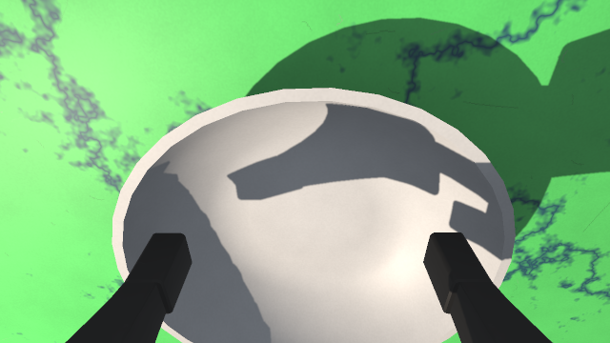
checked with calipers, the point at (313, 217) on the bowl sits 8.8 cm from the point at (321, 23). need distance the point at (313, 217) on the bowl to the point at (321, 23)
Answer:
8.8 cm
